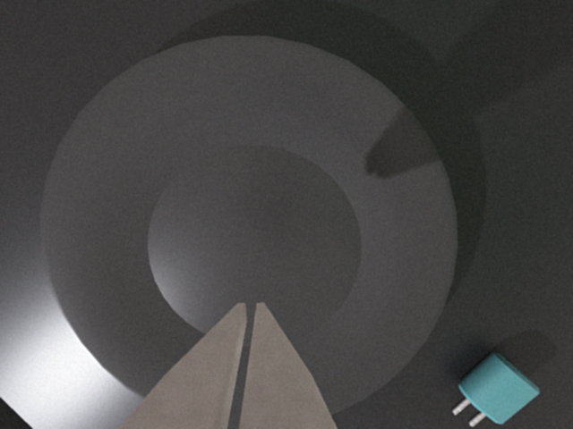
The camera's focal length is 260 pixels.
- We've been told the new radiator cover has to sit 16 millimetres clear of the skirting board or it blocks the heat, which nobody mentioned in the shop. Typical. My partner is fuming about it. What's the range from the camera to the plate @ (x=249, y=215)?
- Looks like 174 millimetres.
